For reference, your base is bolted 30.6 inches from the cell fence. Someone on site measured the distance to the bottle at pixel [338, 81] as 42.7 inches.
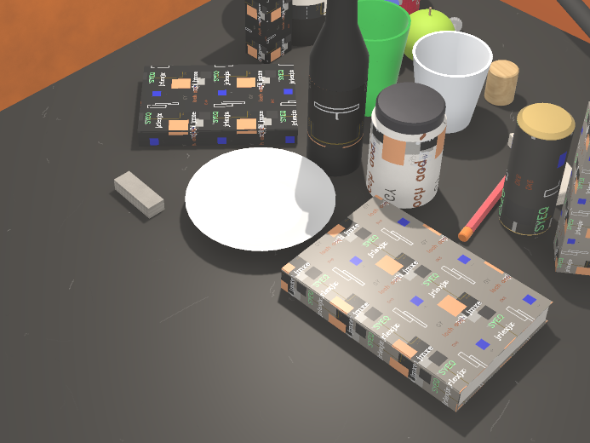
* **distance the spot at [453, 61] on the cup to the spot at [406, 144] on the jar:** 8.1 inches
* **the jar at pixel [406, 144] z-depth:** 42.2 inches
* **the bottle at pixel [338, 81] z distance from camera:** 42.7 inches
